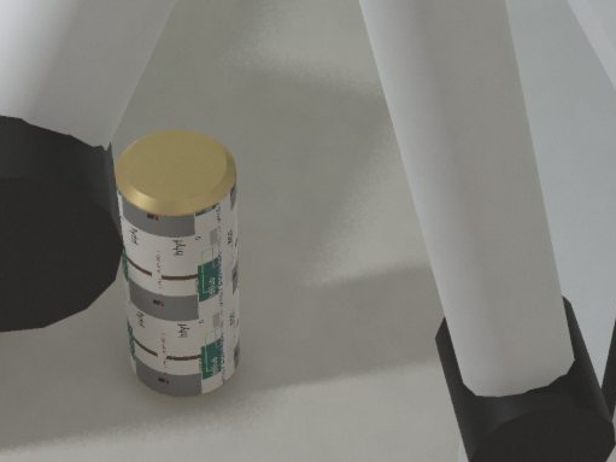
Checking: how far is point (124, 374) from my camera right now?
Its depth is about 87.7 centimetres.
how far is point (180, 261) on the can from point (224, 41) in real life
Estimated: 28.5 centimetres.
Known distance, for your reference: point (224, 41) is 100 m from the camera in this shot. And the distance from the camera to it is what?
I think there's been a mix-up: it looks like 105 centimetres, not 100 m.
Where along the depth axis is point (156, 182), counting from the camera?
Maybe 77.9 centimetres.
